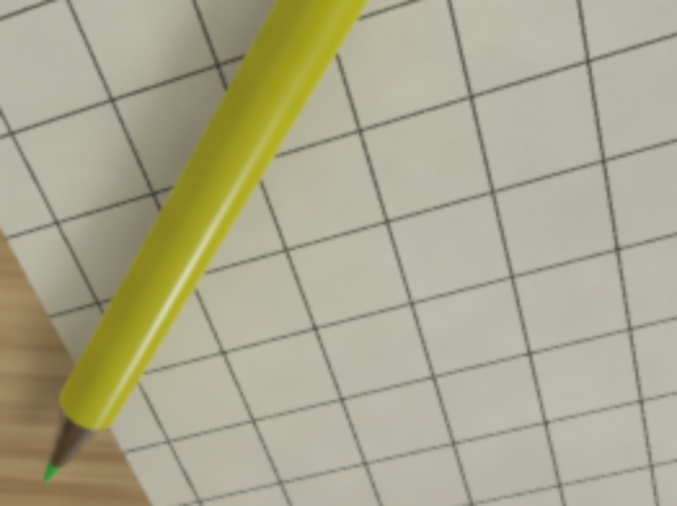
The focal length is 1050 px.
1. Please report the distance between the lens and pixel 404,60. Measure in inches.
7
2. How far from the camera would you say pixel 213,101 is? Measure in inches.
7.1
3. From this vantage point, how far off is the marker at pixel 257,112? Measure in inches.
6.6
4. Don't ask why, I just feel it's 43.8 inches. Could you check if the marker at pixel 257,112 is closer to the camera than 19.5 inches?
Yes
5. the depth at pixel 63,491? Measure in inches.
9
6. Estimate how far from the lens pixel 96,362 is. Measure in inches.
7.6
